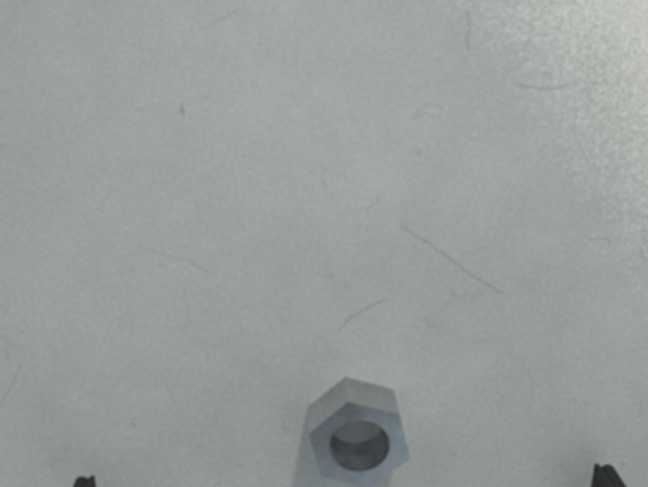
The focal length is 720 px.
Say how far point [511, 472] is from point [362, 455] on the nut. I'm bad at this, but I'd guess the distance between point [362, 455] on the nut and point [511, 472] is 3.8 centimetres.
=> Around 3.6 centimetres.
